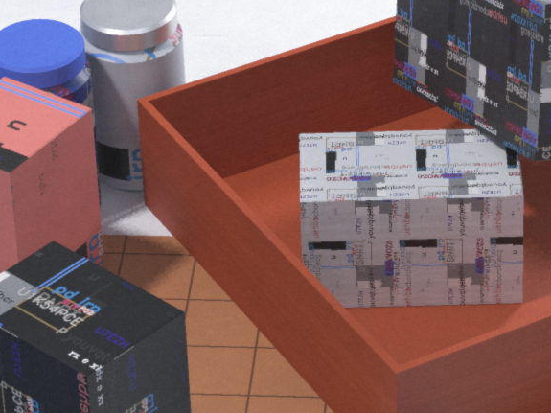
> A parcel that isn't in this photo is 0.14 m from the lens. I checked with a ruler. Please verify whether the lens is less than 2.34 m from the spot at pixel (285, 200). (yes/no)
yes
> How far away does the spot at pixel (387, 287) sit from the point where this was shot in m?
1.9 m
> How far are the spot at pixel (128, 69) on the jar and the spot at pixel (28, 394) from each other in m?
0.33 m
